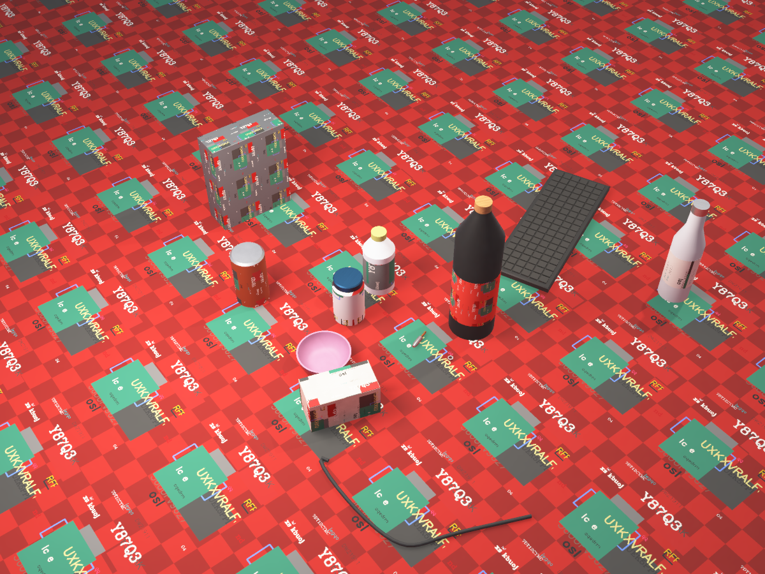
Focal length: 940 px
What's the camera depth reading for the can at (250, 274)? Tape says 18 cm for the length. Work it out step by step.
Actual span ≈ 18.0 cm (your figure)
Opposite edges: (245, 242), (255, 307)
Span in pixels = sqrt((255 - 245)^2 + (307 - 242)^2) = 66 px
Depth = focal length * actual span / span in pixels = 940 * 18.0 / 66 = 256.4 cm
